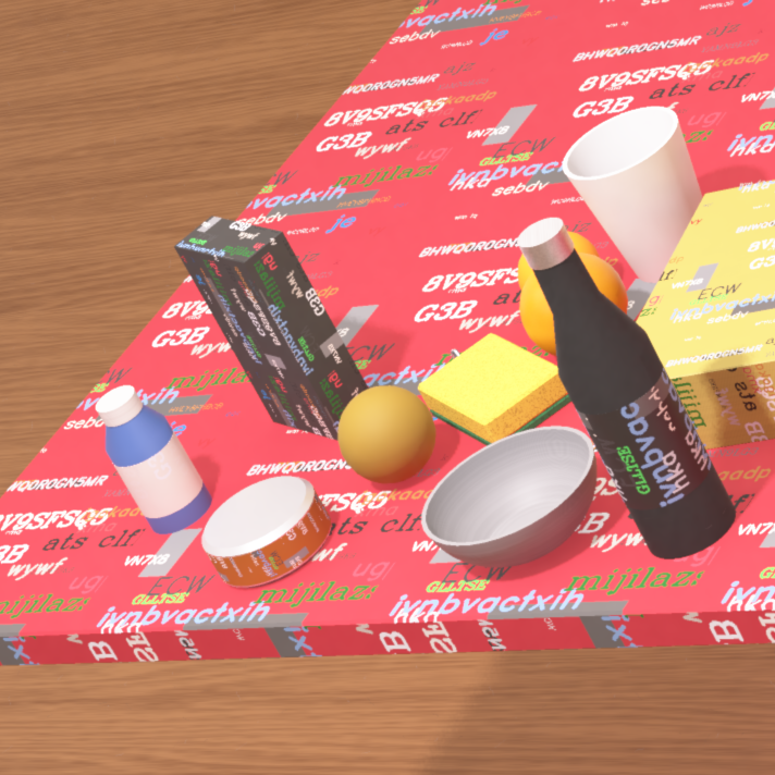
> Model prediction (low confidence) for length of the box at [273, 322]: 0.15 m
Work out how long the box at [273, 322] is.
around 0.17 m
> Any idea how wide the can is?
0.08 m or so.
